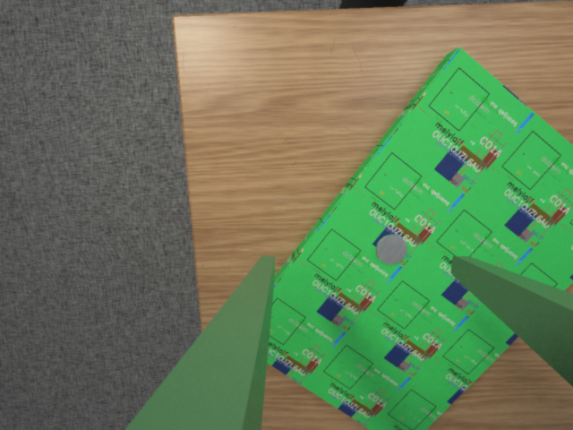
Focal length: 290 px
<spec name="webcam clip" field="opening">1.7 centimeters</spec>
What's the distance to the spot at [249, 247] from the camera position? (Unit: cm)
approx. 22.1 centimeters
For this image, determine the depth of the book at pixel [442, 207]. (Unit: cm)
approx. 19.9 centimeters
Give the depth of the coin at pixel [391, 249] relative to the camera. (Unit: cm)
approx. 20.3 centimeters
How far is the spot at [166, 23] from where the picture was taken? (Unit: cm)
approx. 81.5 centimeters
